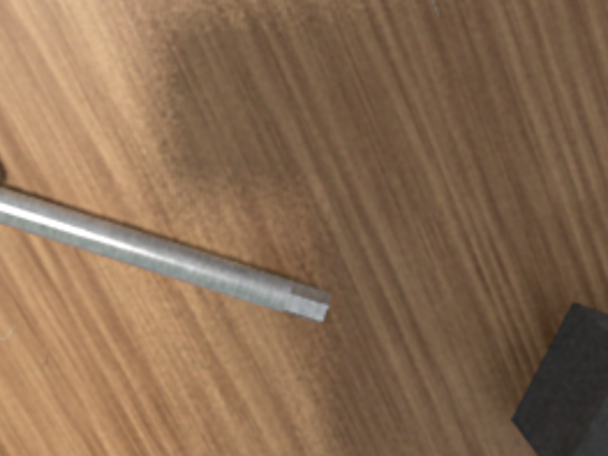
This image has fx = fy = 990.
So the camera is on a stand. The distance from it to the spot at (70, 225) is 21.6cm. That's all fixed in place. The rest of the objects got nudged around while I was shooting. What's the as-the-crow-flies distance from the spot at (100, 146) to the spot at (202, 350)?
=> ~5.6cm
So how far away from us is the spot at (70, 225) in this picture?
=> 21.6cm
